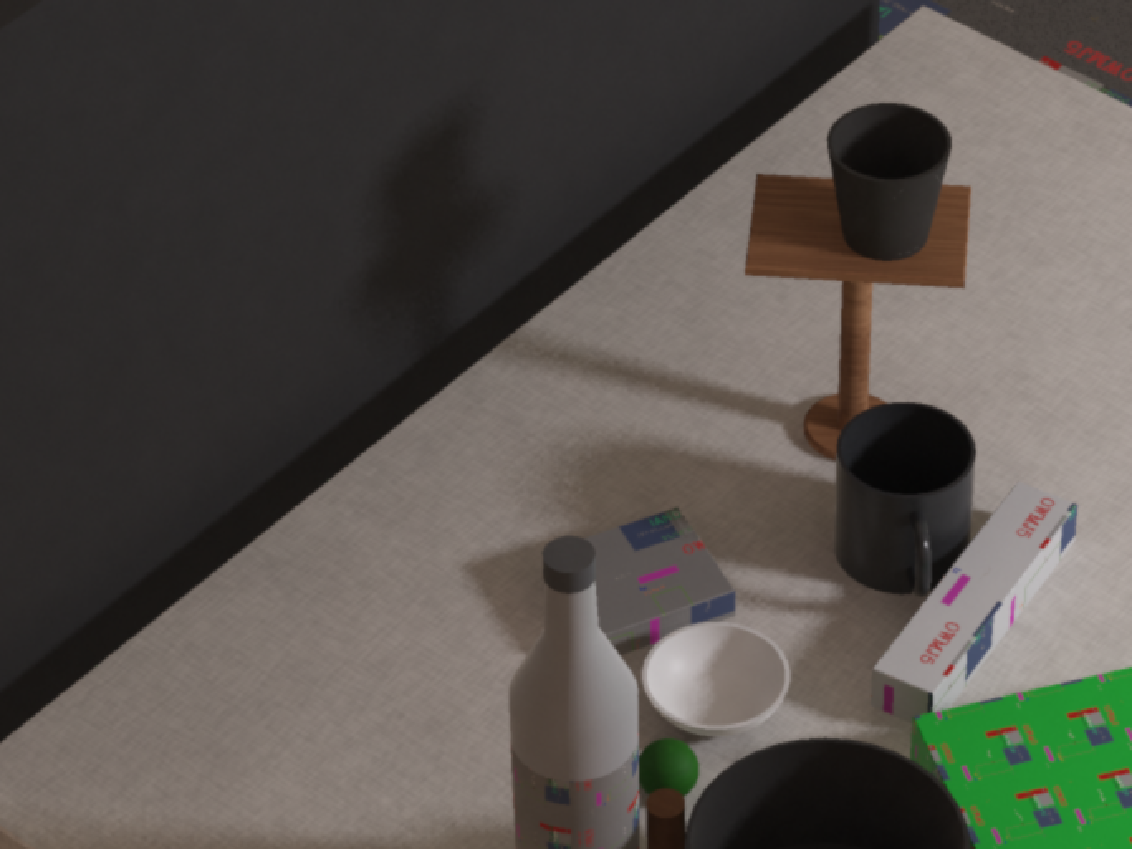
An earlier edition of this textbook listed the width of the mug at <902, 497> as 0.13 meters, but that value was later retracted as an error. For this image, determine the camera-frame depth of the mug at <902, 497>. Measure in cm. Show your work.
Actual size: about 8.9 cm
Opposite edges: (834, 496), (972, 501)
Apparent size = sqrt((972 - 834)^2 + (501 - 496)^2) = 138 px
Focal length: about 4340 px
Distance = focal length * actual size / apparent size = 4340 * 8.9 / 138 = 279.9 cm
